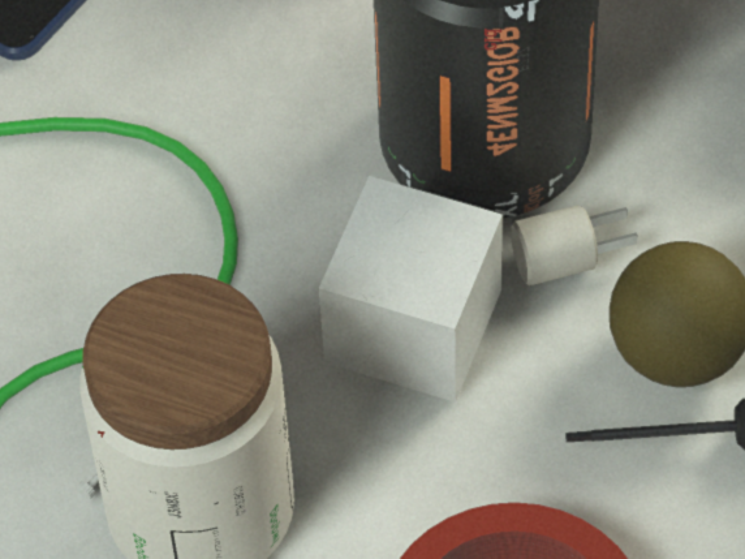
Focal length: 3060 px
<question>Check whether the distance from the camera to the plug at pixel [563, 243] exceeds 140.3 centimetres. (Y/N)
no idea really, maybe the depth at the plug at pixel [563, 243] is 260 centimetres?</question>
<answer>N</answer>
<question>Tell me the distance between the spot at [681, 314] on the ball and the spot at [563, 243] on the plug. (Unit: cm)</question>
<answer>7.2 centimetres</answer>
